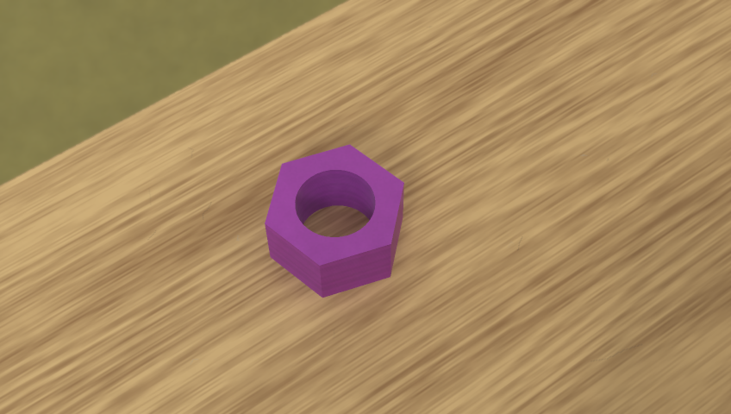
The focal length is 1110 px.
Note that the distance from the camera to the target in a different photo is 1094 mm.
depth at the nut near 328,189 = 292 mm.
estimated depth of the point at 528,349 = 275 mm.
